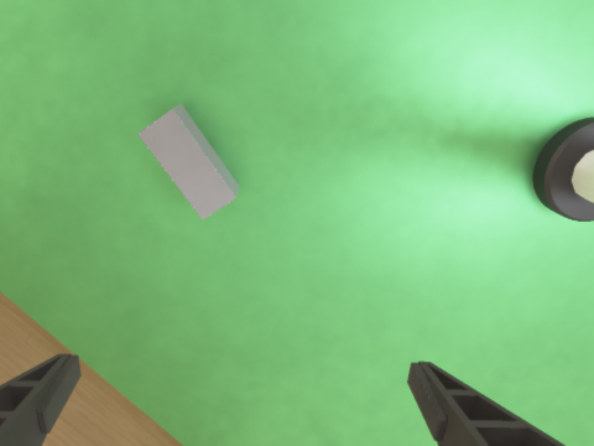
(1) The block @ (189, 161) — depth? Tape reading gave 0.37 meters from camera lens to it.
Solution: 0.37 meters
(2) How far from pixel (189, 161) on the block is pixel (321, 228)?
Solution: 0.153 meters
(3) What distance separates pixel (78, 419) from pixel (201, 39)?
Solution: 0.73 meters
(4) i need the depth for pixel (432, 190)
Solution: 0.441 meters
